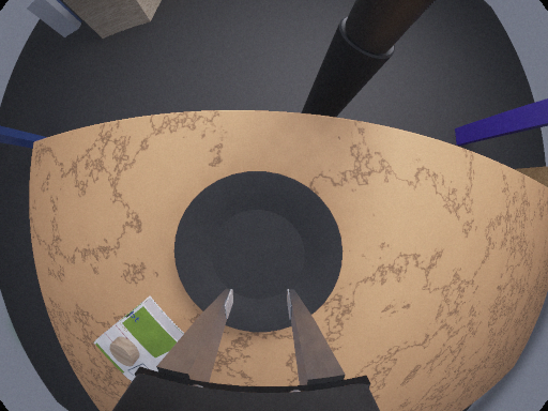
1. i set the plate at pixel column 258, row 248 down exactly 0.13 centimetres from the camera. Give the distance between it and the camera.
It looks closer to 22.9 centimetres, so I'd double-check that 0.13 centimetres.
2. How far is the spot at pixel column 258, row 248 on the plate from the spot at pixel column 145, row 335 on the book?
20.9 centimetres
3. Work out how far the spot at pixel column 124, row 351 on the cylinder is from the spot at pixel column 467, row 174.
59.2 centimetres
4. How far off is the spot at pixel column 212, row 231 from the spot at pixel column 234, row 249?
3.2 centimetres
